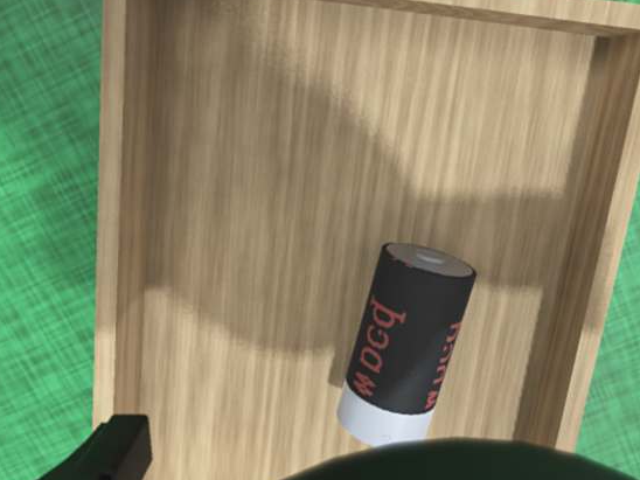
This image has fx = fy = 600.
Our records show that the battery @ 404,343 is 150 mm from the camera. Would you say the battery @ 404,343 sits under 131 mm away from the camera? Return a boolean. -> False
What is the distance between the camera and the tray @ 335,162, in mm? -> 165 mm.
